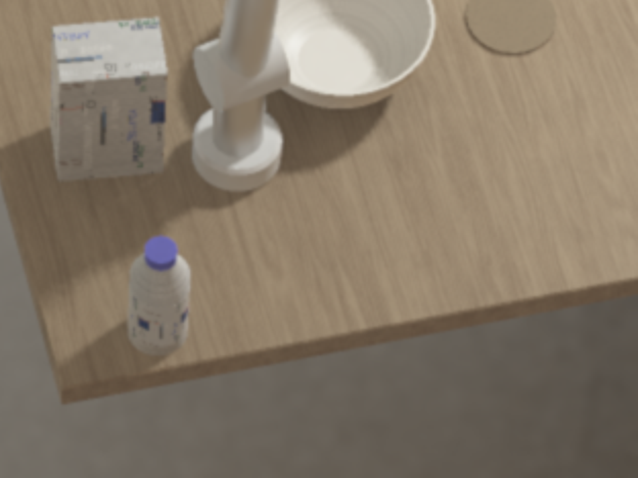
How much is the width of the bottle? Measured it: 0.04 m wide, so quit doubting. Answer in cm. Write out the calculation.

True size ≈ 4.0 cm (from the question)
There's nothing to calculate: the width is 4.0 cm.
